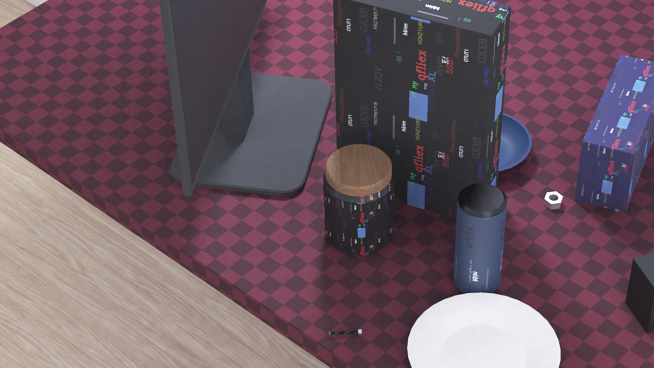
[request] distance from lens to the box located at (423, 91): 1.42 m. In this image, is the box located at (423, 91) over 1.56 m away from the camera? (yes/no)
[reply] No
